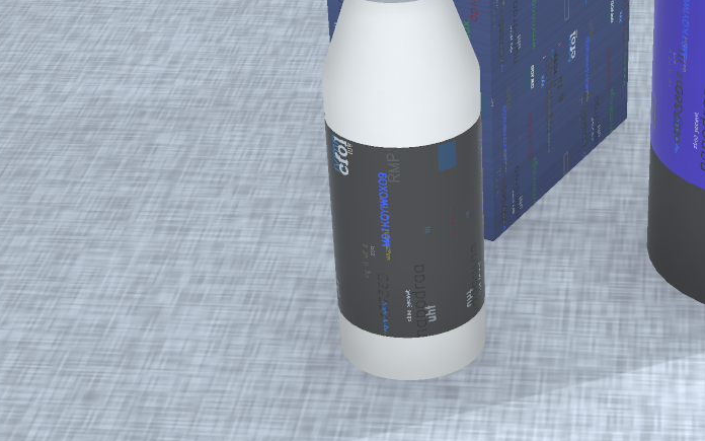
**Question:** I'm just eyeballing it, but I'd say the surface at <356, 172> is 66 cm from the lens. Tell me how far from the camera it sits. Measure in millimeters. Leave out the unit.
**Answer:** 507

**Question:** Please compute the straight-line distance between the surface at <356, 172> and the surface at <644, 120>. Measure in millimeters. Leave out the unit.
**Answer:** 198

